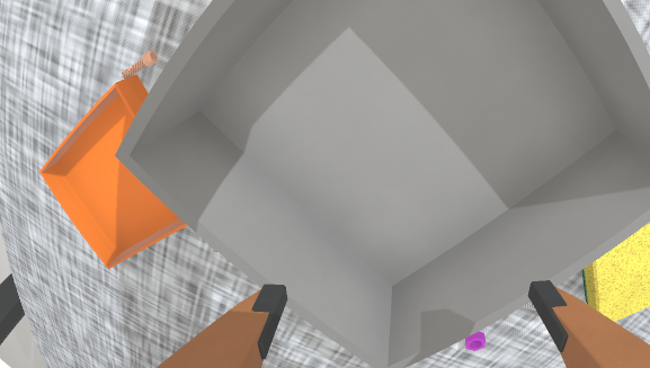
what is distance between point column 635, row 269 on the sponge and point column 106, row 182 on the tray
39.7 centimeters.
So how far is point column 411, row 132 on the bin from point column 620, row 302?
19.5 centimeters.
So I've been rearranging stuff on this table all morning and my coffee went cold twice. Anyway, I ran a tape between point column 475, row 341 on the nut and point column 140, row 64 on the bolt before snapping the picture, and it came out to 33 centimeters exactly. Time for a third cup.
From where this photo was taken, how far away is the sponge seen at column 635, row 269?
18 centimeters.
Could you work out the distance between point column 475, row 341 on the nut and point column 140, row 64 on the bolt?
33 centimeters.
